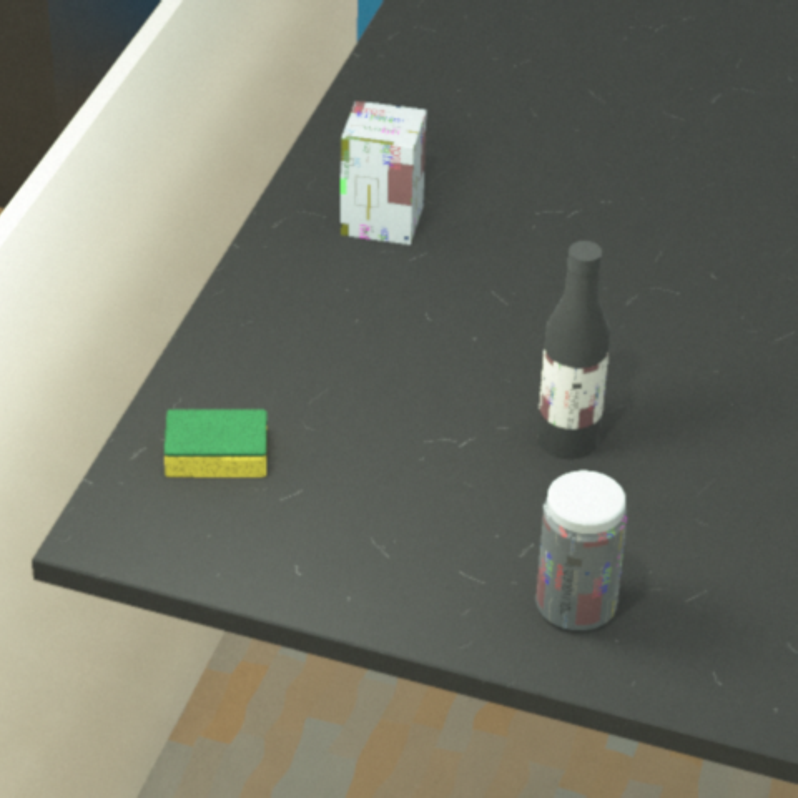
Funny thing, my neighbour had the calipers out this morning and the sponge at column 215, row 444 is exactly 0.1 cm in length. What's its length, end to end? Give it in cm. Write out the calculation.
0.1 cm can't be right, so I'll go by the picture.
Distance ~ 234.7 cm
Endpoints: (165, 443), (265, 443)
Apparent size = 265 - 165 = 100 px
Focal length ~ 2460 px
True size = distance * apparent size / focal length = 234.7 * 100 / 2460 = 9.5 cm
